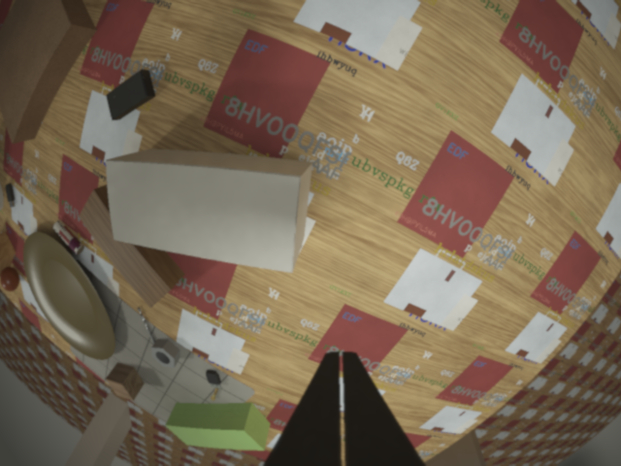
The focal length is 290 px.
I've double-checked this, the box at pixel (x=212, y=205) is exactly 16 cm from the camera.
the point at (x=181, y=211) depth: 16 cm
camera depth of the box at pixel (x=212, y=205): 16 cm
